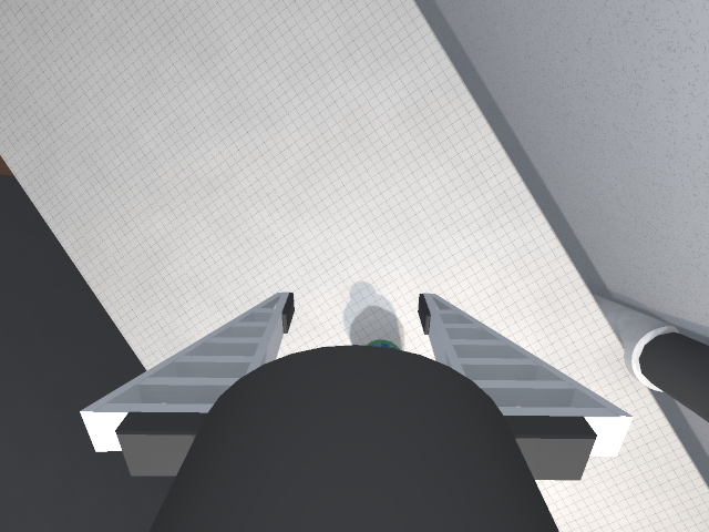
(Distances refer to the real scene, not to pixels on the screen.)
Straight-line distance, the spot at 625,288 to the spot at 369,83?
About 18.5 in
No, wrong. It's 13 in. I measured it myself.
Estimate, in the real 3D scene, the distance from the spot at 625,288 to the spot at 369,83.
13 in
